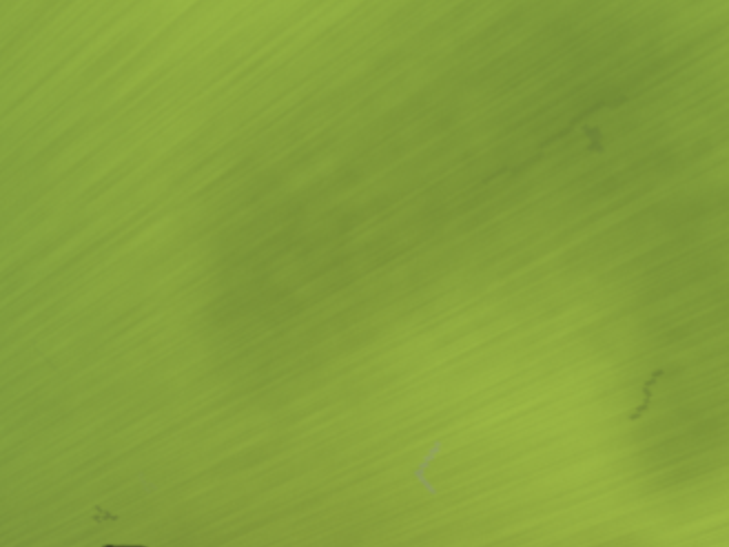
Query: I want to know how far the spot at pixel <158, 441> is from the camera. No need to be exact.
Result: about 16 centimetres
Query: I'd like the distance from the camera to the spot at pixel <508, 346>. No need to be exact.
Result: about 13 centimetres
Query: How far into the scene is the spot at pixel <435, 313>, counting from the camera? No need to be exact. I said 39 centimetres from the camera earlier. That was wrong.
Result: about 13 centimetres
